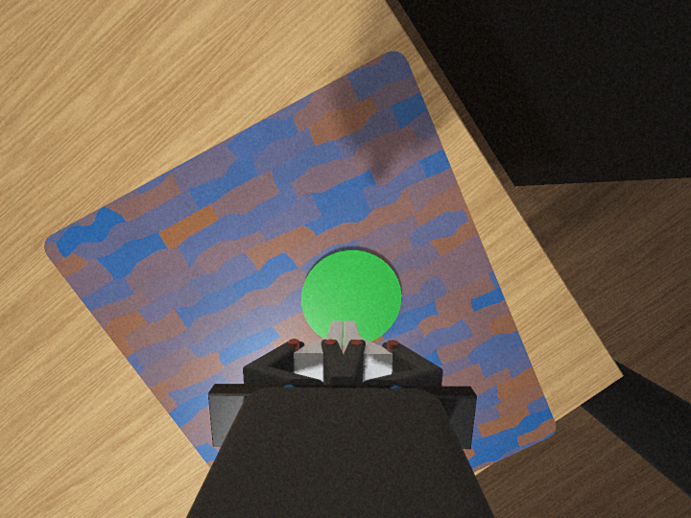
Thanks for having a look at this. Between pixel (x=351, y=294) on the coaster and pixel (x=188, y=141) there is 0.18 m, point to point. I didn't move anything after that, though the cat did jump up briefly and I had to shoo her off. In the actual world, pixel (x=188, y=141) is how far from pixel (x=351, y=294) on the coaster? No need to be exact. 0.18 m.
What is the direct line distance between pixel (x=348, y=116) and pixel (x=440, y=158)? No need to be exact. About 0.08 m.
